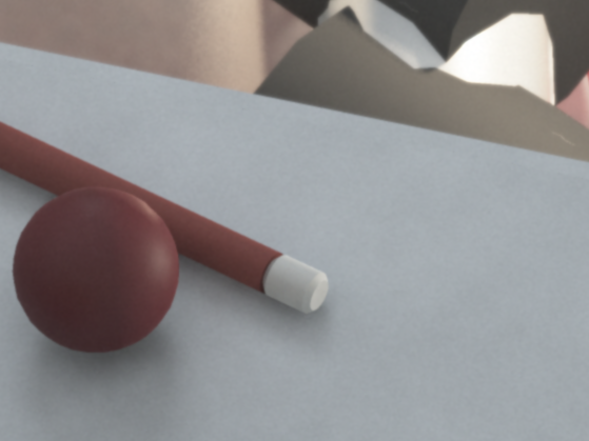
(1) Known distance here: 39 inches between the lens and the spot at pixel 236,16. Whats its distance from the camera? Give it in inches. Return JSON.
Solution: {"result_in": 39}
